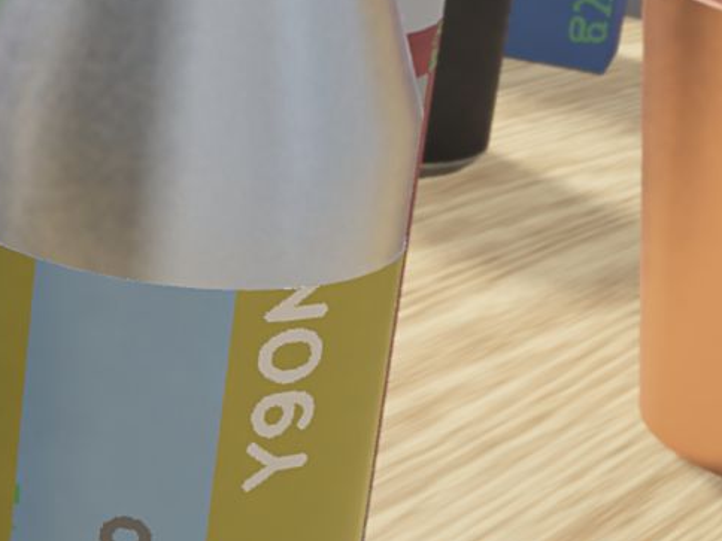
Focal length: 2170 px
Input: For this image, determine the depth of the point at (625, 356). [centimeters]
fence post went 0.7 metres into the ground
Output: 41.5 cm
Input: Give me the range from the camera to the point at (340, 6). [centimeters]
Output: 19.5 cm
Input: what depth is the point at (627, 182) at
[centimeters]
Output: 53.3 cm
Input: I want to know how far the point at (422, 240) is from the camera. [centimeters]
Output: 46.6 cm
